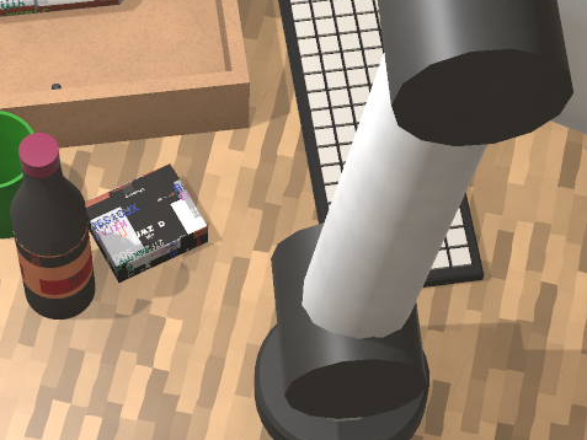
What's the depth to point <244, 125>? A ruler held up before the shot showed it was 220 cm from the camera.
220 cm
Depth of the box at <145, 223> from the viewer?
211 cm
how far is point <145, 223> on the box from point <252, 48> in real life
25 cm
